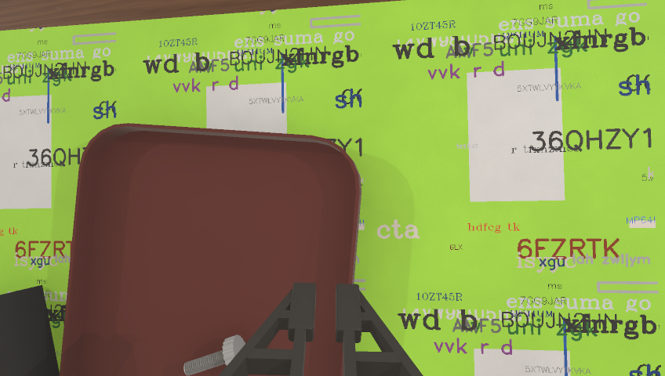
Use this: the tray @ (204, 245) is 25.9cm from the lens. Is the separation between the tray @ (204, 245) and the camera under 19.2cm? No
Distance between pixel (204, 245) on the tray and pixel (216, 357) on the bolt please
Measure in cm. 6.6cm
